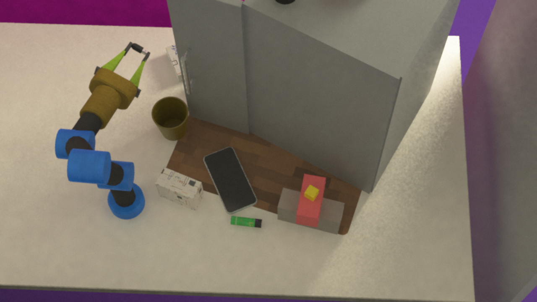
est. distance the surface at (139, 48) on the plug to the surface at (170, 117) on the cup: 0.18 meters
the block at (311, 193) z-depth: 1.71 meters
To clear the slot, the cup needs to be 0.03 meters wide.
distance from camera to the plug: 1.84 meters
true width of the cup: 0.08 meters
